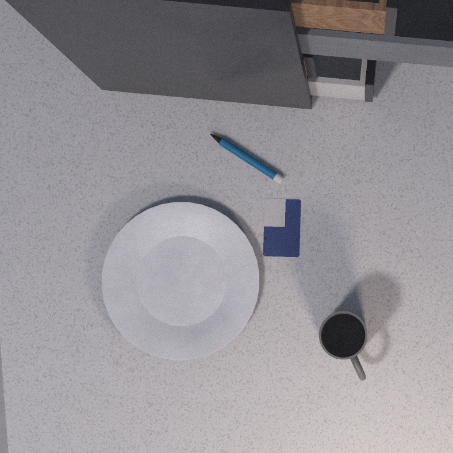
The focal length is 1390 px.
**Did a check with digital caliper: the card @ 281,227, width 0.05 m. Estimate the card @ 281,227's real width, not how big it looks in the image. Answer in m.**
0.05 m

